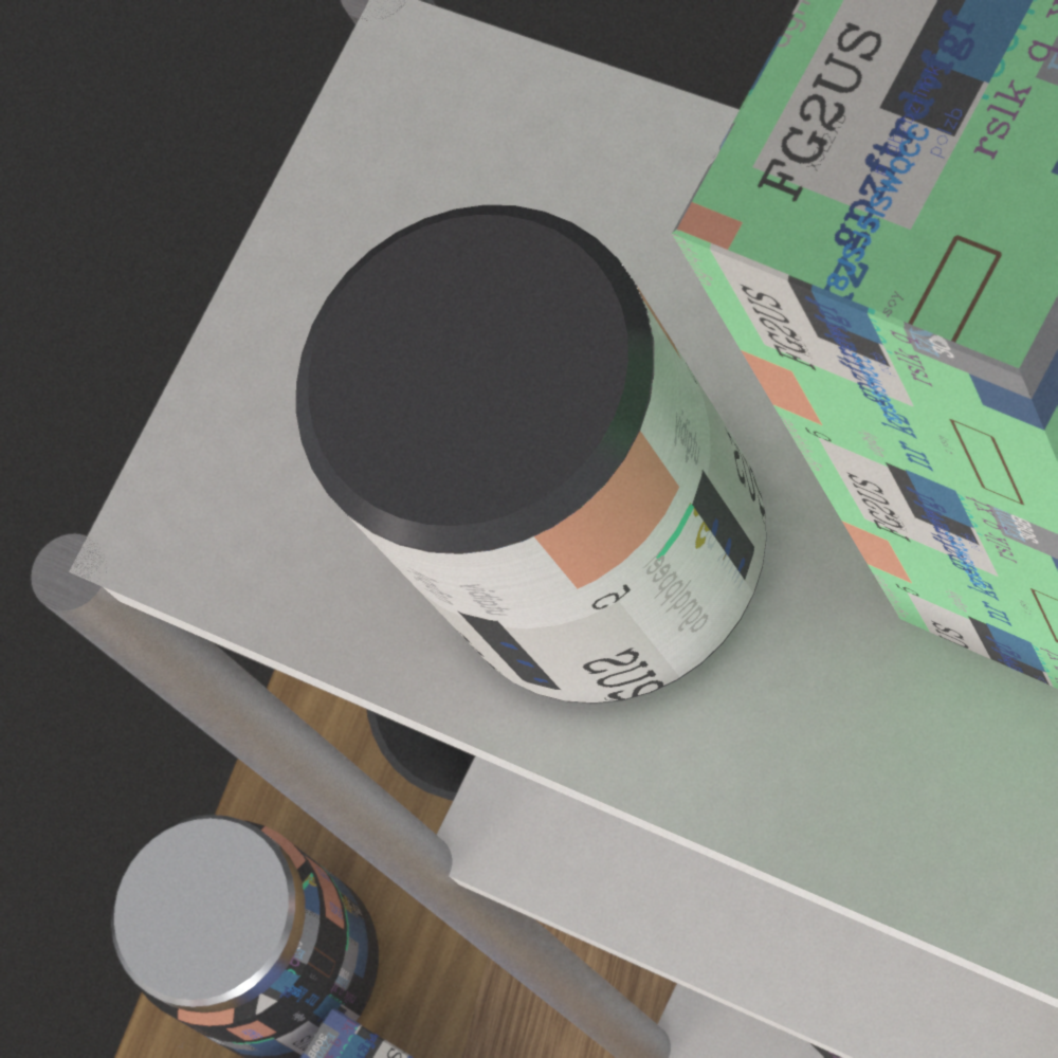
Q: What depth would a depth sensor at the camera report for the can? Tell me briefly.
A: About 70.9 cm.
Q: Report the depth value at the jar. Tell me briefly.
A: Approximately 131.8 cm.
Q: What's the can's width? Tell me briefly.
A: 7.2 cm, roughly.
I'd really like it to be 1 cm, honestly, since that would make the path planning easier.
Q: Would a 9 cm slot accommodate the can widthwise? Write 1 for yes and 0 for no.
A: 1
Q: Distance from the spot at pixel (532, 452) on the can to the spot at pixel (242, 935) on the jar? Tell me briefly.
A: 63.9 cm or so.
